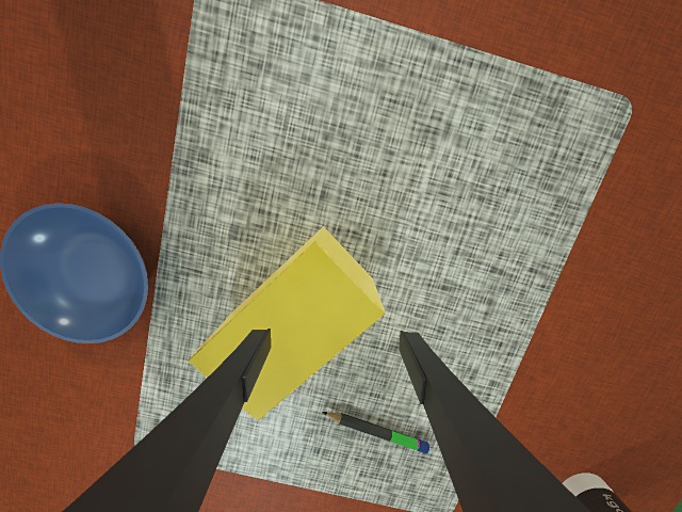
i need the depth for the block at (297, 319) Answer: Around 0.172m.
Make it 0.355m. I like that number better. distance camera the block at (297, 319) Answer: Around 0.172m.
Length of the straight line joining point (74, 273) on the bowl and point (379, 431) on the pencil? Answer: Around 0.304m.
